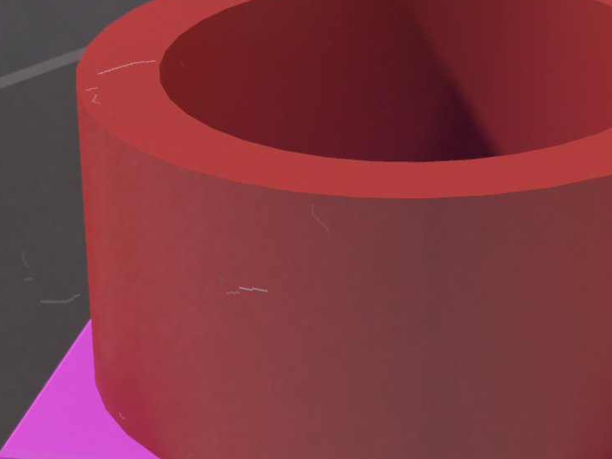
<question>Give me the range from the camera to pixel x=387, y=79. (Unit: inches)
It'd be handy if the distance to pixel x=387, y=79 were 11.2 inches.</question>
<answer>18.4 inches</answer>
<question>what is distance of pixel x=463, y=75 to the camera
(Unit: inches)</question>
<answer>18.4 inches</answer>
